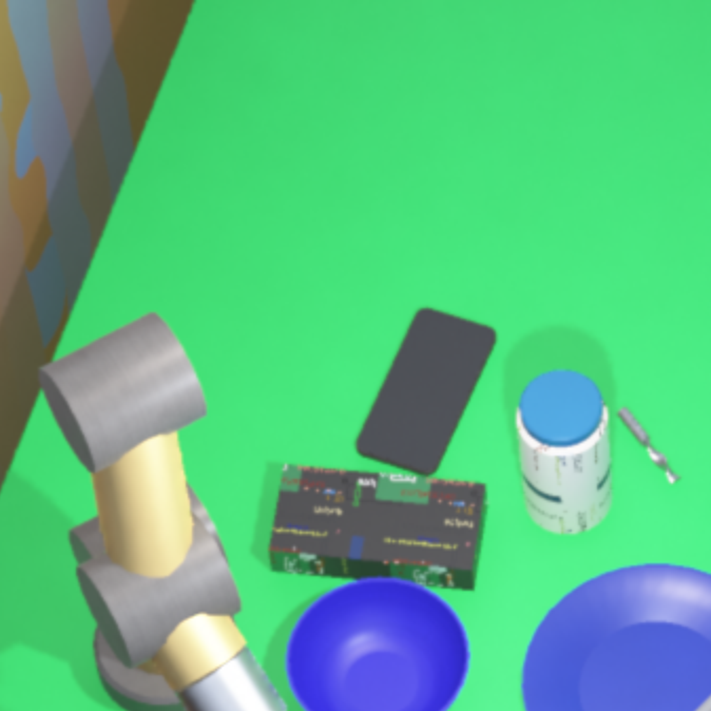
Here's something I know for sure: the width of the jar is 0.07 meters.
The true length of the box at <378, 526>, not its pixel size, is 0.17 meters.
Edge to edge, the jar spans 0.07 meters.
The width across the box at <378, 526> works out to 0.09 meters.
